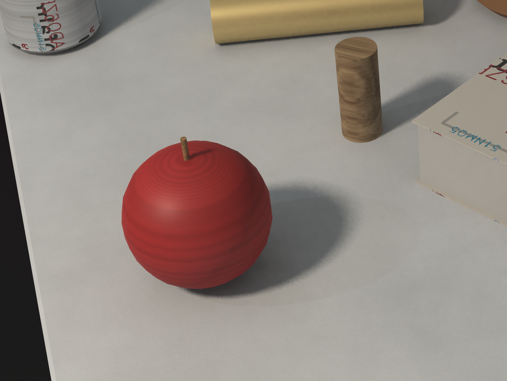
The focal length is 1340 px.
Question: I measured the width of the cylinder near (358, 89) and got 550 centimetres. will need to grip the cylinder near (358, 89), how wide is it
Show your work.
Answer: 550 centimetres can't be right, so I'll go by the picture.
Depth ≈ 61.7 cm
Edge pixels: (338, 91), (379, 88)
Apparent size = √((379 − 338)² + (91 − 88)²) = 41 px
Real size = depth × apparent size / focal length = 61.7 × 41 / 1340 = 1.9 cm
